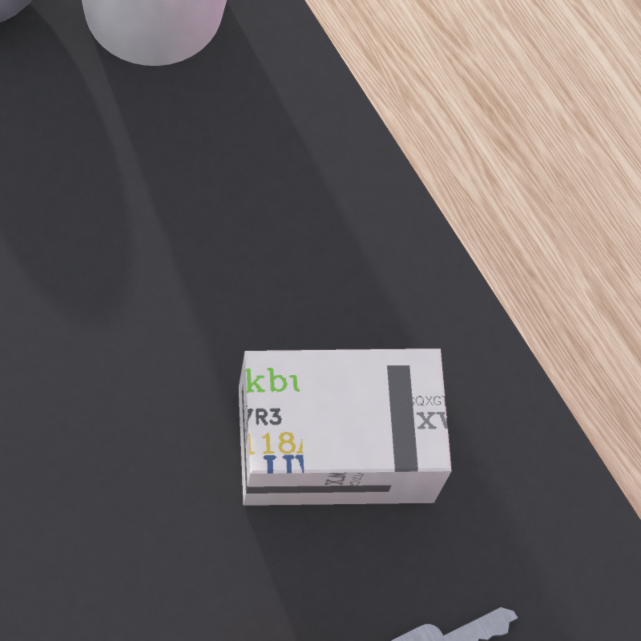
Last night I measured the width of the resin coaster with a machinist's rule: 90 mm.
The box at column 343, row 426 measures 63 mm across.
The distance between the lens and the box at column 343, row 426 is 540 mm.
